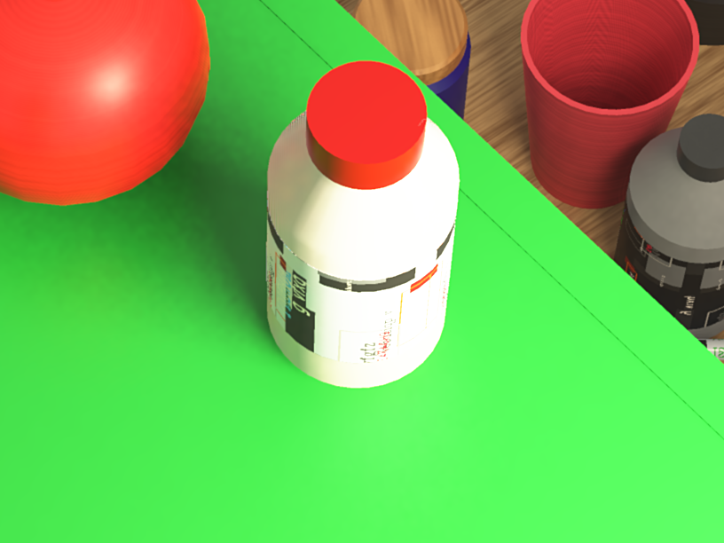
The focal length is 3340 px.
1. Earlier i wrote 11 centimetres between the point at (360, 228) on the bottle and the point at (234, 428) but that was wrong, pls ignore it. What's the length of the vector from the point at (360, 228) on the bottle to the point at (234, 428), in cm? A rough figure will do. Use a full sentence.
The straight-line distance between the point at (360, 228) on the bottle and the point at (234, 428) is 9 centimetres.
